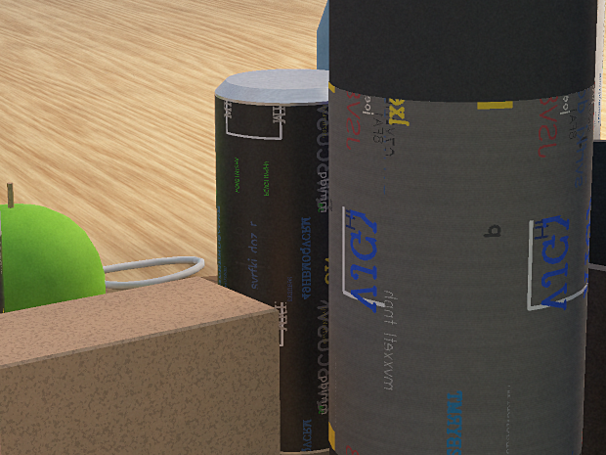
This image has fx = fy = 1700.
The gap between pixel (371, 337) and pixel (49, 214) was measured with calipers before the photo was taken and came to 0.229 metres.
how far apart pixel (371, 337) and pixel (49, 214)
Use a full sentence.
Measured point to point, pixel (371, 337) and pixel (49, 214) are 0.229 metres apart.
